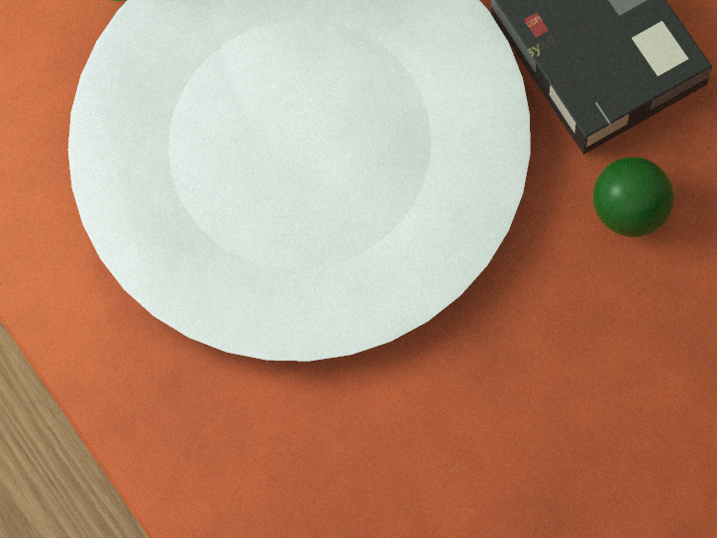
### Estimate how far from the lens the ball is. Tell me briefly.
Approximately 104.2 centimeters.

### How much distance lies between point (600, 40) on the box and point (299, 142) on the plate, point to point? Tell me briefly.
Roughly 16.3 centimeters in a straight line.

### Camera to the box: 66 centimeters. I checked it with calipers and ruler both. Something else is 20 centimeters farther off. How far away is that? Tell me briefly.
That would be 86 centimeters.

